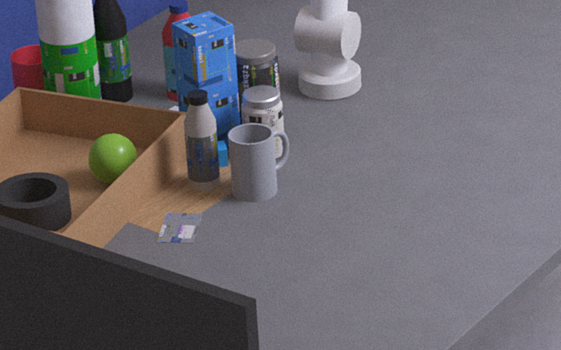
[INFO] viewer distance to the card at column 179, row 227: 3.32 m
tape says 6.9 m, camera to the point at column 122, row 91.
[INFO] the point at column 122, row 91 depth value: 6.9 m
